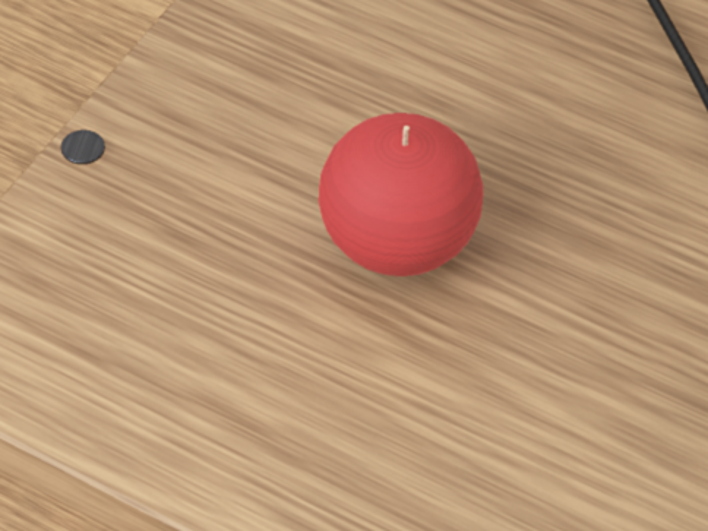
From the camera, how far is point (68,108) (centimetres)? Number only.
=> 202.6
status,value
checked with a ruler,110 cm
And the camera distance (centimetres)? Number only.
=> 110
